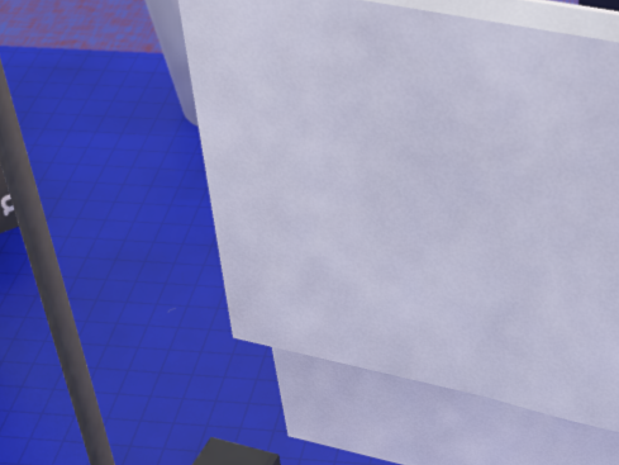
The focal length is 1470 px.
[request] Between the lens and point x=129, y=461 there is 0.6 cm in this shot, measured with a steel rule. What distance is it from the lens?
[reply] I think there's been a mix-up: it looks like 0.6 metres, not 0.6 cm.
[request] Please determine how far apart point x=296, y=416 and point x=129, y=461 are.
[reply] Approximately 0.175 metres.
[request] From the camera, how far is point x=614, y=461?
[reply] Approximately 0.394 metres.
